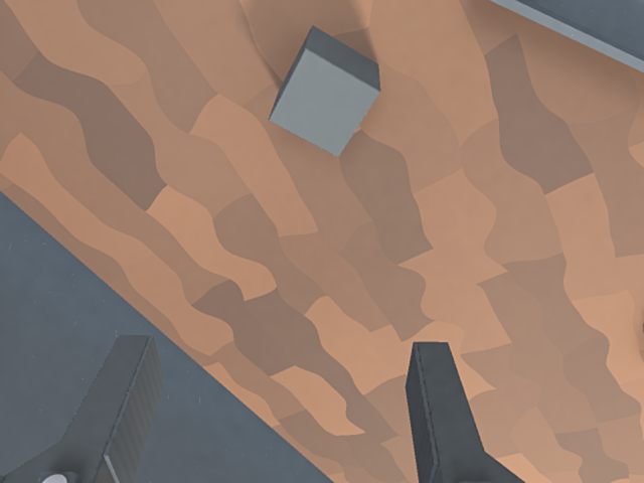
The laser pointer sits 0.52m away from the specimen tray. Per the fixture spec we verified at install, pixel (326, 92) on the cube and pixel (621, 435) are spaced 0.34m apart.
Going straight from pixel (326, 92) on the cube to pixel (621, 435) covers 0.34m.
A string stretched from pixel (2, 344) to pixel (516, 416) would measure 0.332m.
